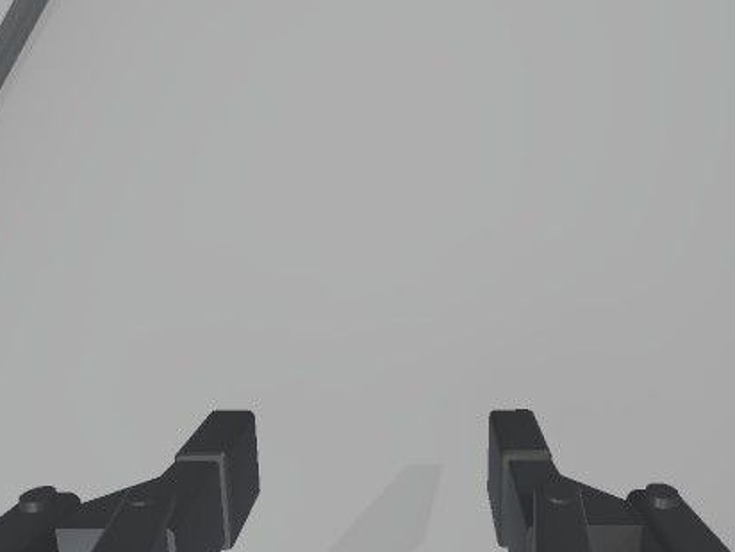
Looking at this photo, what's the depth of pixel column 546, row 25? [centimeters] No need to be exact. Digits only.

10

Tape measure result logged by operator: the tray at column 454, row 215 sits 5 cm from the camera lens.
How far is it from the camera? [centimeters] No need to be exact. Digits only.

5

